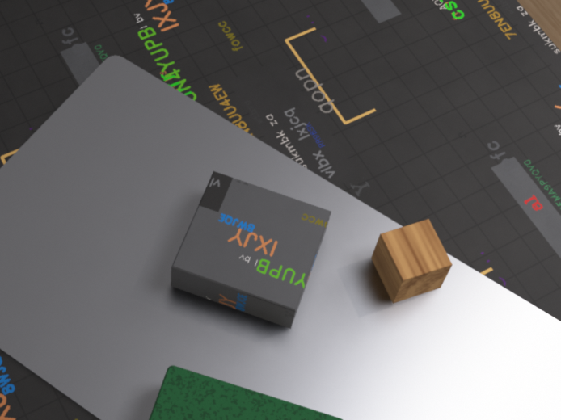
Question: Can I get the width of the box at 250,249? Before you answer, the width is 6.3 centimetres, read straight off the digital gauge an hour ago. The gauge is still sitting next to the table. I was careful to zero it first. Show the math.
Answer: True size ~ 6.3 cm (from the question)
No estimate is needed, so the answer is 6.3 cm.
